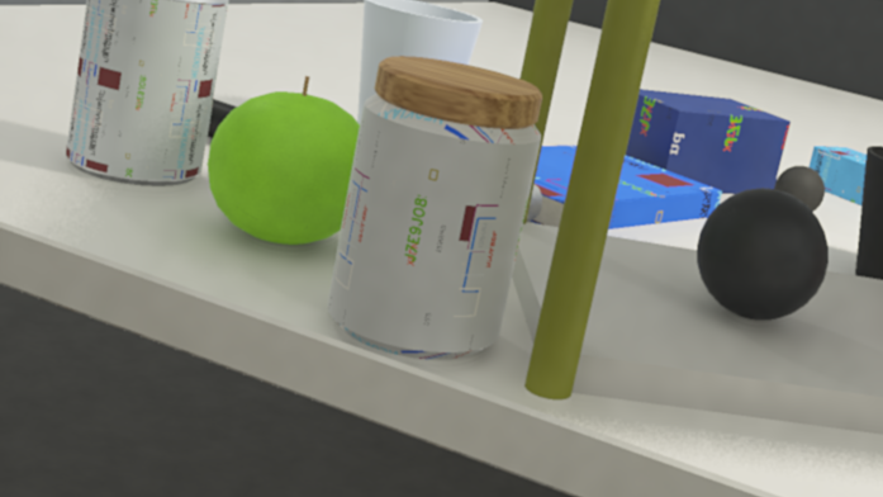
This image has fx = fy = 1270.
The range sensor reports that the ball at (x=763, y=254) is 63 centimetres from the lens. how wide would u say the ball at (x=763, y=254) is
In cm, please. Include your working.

Depth = 63.0 cm (given)
Opposite edges: (697, 254), (827, 254)
Apparent size = 827 - 697 = 130 px
True size = depth * apparent size / focal length = 63.0 * 130 / 1270 = 6.4 cm
